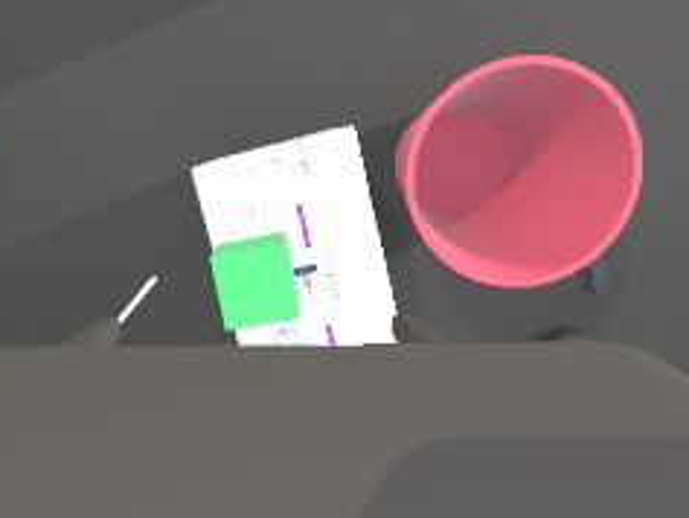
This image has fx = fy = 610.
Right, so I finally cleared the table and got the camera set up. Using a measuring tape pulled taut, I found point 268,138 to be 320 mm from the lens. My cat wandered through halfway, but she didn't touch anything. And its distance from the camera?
320 mm
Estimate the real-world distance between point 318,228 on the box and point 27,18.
199 mm
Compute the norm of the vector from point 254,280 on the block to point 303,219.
38 mm
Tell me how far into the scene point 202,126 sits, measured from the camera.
315 mm
